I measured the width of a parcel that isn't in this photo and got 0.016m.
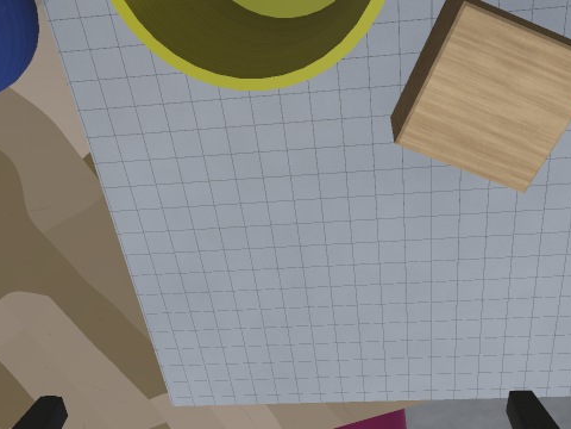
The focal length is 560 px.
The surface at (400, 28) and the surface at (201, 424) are 0.24m apart.
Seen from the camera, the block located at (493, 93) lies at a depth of 0.18m.
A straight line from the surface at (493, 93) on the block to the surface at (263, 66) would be 0.08m long.
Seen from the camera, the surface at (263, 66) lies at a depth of 0.15m.
